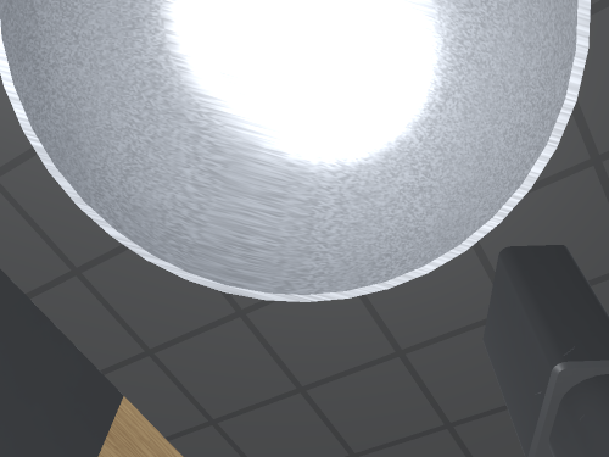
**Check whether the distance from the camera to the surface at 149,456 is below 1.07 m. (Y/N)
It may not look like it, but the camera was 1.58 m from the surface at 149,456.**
N

